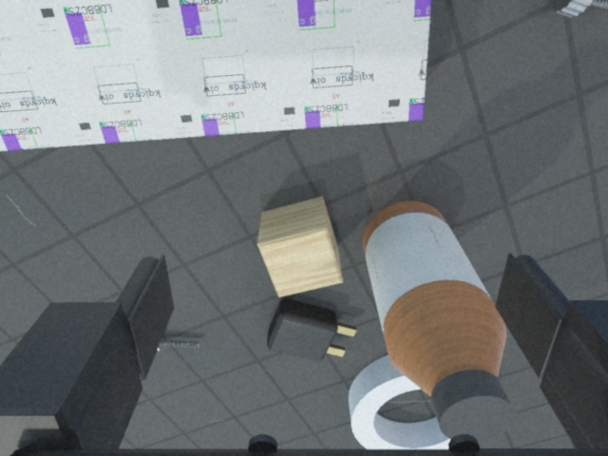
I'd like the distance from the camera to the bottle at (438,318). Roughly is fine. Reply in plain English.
Maybe 8 inches.

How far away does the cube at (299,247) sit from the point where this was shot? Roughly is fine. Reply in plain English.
It's roughly 10 inches from the lens.

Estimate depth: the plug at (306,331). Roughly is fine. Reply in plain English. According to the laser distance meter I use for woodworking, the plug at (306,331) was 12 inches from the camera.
No need to estimate: it's 12 inches.

